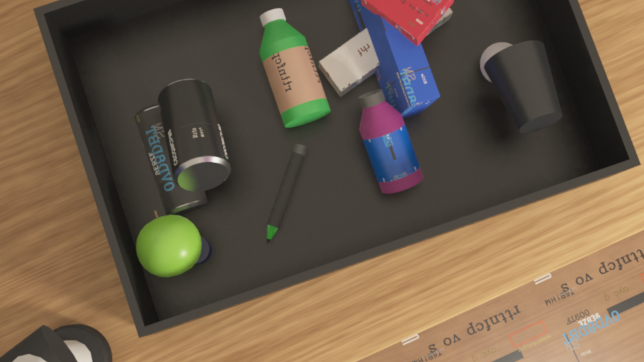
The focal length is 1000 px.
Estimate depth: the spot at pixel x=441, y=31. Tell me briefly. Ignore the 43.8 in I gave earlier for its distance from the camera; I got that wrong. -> Looks like 50.4 in.
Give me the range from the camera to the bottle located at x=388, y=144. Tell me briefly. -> About 46.9 in.
